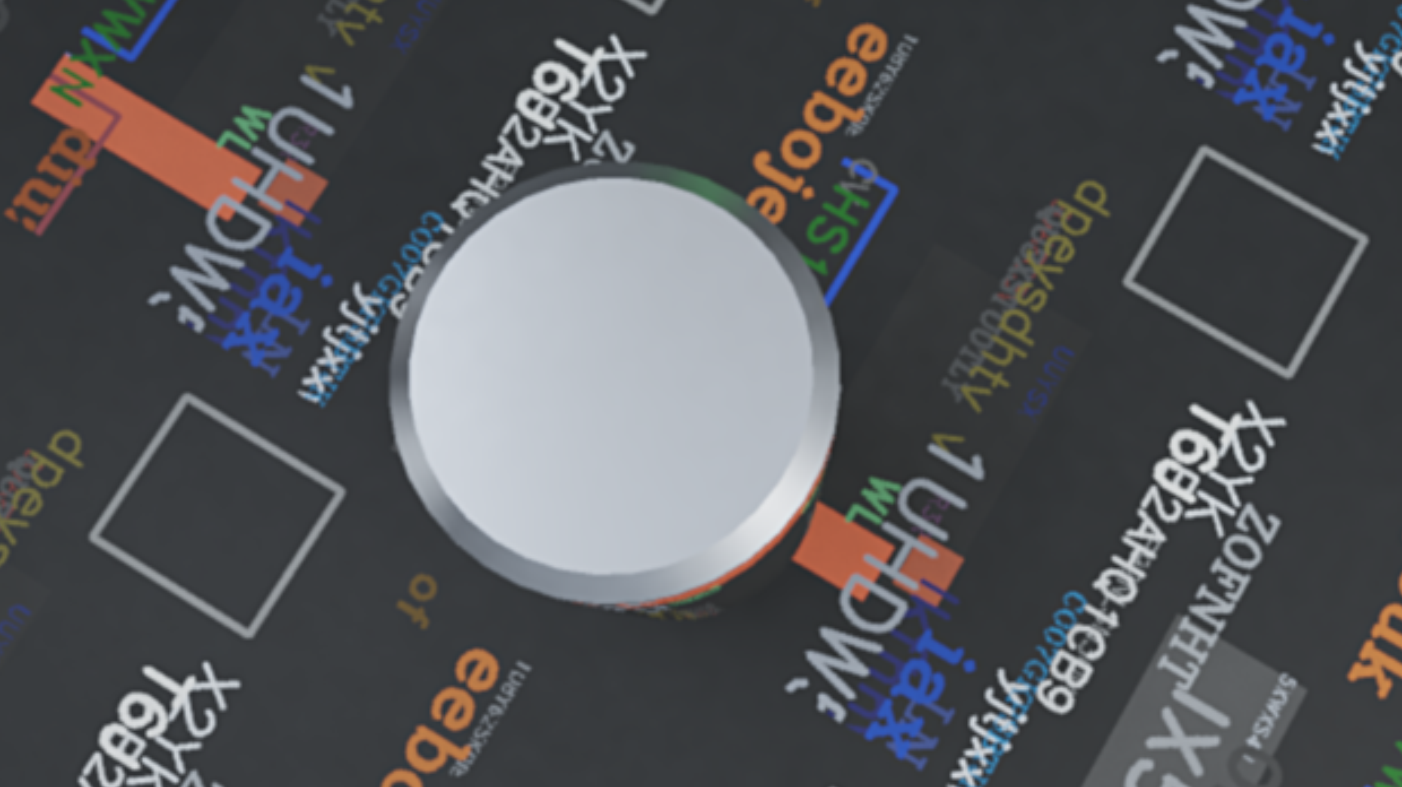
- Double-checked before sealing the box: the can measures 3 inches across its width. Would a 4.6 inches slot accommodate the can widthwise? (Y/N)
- Y
